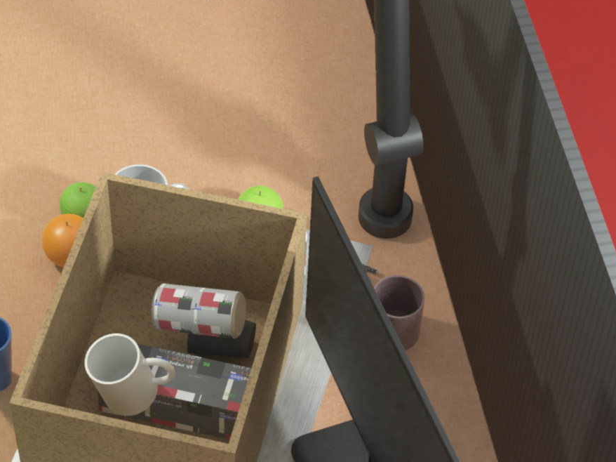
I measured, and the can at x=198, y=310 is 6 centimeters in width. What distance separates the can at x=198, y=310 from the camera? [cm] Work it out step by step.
Real size ≈ 6.0 cm, as given
Endpoints: (196, 333), (201, 288)
Size in the image = sqrt((201 - 196)^2 + (333 - 288)^2) = 45 px
Focal length ≈ 1780 px
Distance from the camera = focal length * real size / size in the image = 1780 * 6.0 / 45 = 237.3 cm
